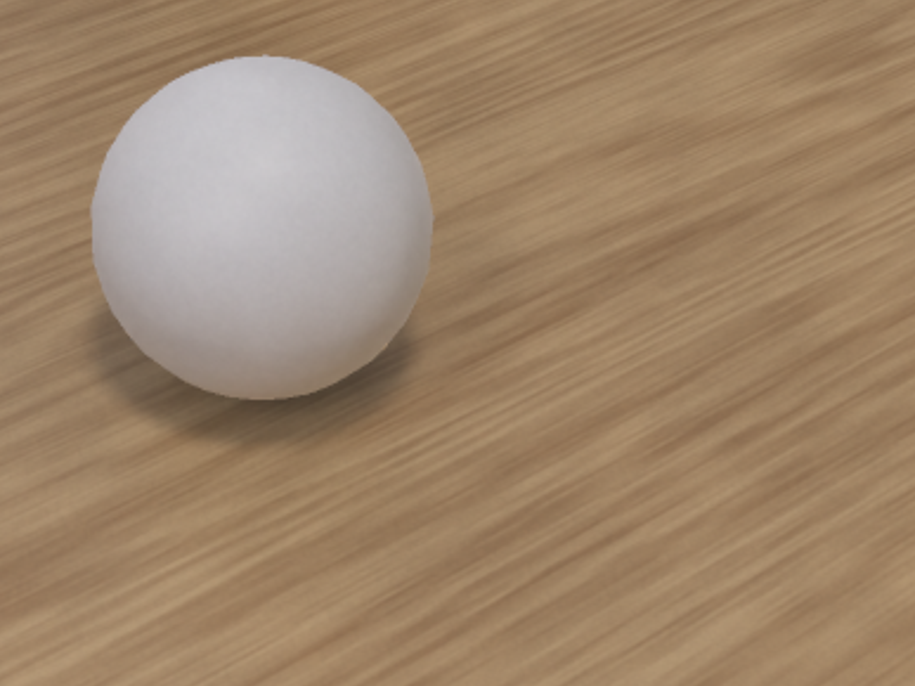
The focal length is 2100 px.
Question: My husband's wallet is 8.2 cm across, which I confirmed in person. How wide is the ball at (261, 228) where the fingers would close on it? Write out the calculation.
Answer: Distance from the camera ≈ 33.7 cm
Edges: (93, 228), (431, 228)
Apparent span = 431 − 93 = 338 px
Physical span = distance from the camera × apparent span / focal length = 33.7 × 338 / 2100 = 5.4 cm
